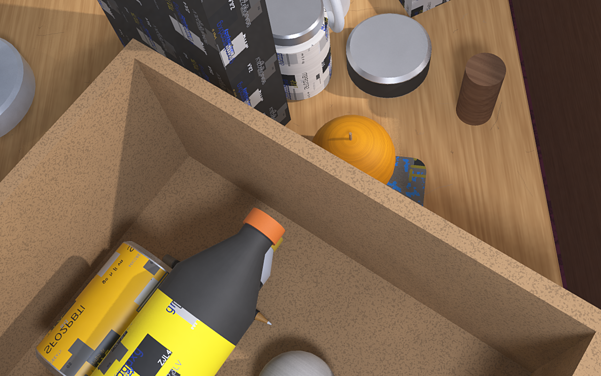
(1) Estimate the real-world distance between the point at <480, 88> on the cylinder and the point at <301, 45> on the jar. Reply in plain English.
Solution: The vector from the point at <480, 88> on the cylinder to the point at <301, 45> on the jar has a length of 0.165 metres.
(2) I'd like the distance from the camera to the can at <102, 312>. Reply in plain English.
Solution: Measured from the camera, the can at <102, 312> is 0.481 metres away.
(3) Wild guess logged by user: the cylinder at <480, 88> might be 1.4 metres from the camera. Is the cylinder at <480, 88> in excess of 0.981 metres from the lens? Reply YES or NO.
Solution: NO
